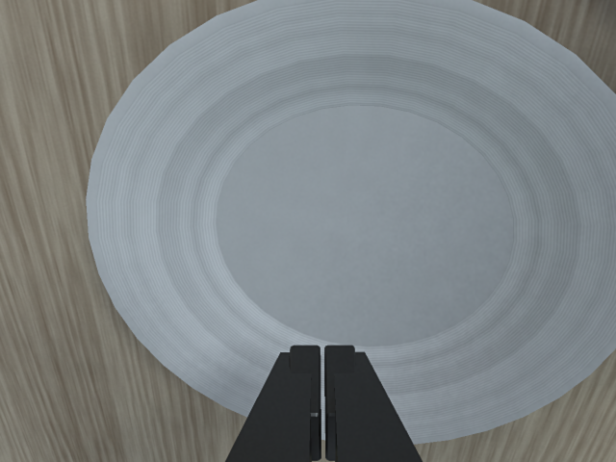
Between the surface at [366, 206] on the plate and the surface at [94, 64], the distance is 0.094m.
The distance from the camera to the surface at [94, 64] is 0.186m.
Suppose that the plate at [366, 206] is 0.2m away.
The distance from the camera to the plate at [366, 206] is 0.2m.
